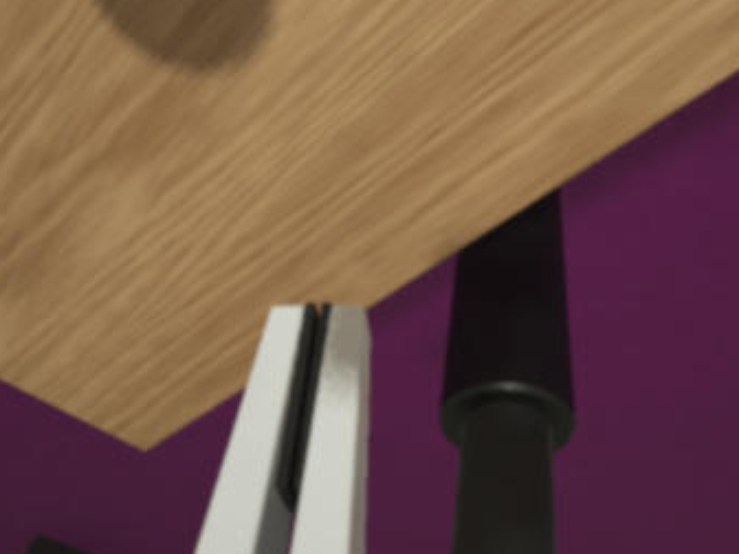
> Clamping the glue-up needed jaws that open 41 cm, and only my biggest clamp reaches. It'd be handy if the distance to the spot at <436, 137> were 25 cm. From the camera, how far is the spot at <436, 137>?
Measured from the camera, the spot at <436, 137> is 31.5 cm away.
